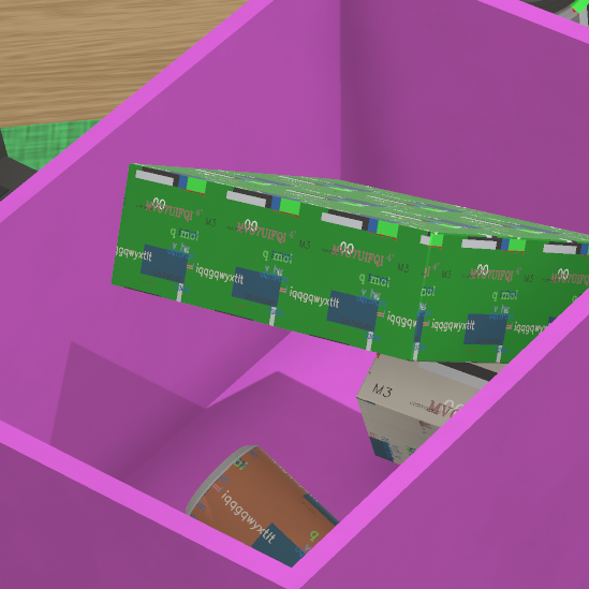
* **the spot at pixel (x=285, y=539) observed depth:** 1.93 metres.
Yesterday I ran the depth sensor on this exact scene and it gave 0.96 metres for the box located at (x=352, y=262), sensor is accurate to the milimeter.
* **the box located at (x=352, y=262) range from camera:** 0.96 metres.
